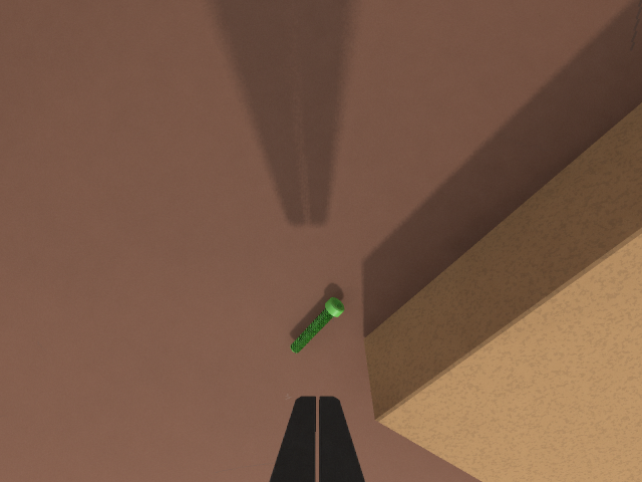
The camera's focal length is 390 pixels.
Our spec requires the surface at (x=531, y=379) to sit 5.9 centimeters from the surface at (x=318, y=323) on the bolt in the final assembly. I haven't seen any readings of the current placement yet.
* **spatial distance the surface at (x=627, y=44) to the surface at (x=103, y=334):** 22.3 centimeters
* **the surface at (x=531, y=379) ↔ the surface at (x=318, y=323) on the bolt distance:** 7.9 centimeters
